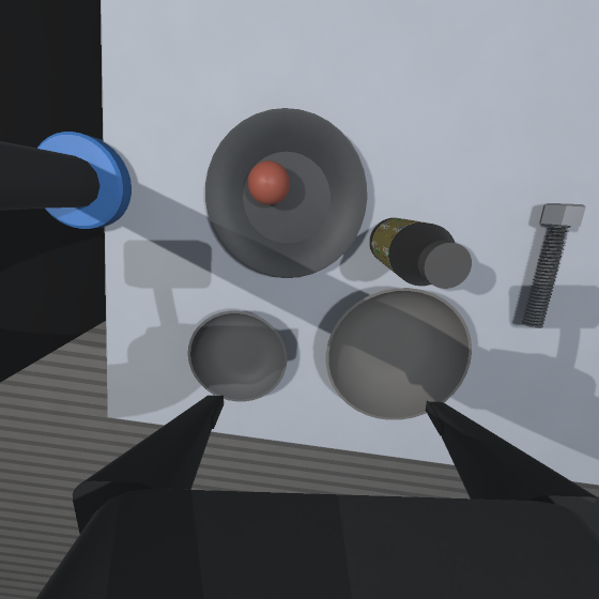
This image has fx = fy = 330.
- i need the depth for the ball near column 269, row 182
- about 29.8 cm
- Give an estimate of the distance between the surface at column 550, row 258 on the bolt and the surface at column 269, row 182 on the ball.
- about 28.7 cm
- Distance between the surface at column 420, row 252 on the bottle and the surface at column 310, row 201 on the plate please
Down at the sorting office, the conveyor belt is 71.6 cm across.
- about 14.9 cm
